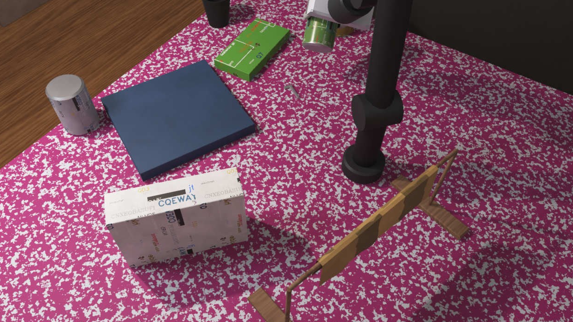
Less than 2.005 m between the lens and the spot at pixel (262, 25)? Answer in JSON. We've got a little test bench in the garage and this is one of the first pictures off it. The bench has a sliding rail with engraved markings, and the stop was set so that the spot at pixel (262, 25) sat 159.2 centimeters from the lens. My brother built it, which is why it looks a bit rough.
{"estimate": true}
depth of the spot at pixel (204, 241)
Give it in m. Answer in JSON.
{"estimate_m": 1.075}
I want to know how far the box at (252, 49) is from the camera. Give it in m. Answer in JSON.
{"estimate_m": 1.514}
